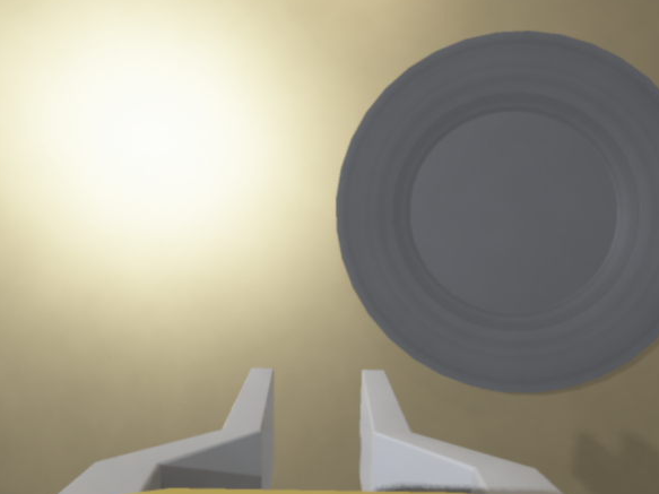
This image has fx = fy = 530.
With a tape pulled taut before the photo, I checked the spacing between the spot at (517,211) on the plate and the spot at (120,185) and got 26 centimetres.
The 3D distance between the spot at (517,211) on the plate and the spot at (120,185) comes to 26 centimetres.
